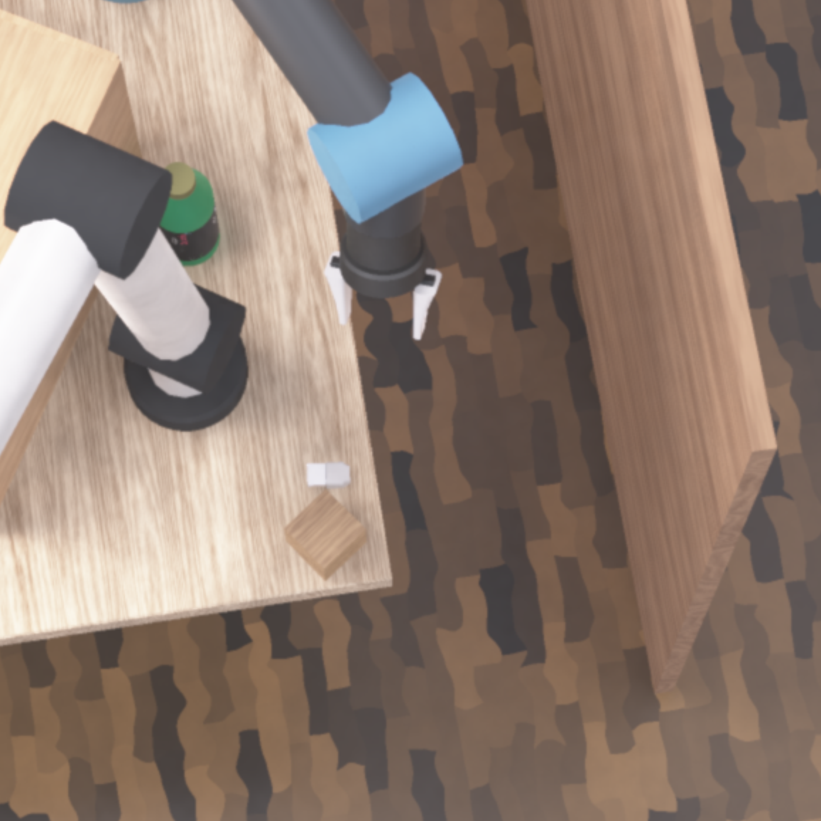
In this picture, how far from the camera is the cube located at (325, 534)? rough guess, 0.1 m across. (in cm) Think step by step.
Physical size ≈ 5.6 cm
Edge pixels: (302, 557), (348, 511)
Size in the image = sqrt((348 - 302)^2 + (557 - 511)^2) = 65 px
Focal length ≈ 3160 px
Depth = focal length * physical size / size in the image = 3160 * 5.6 / 65 = 272.2 cm
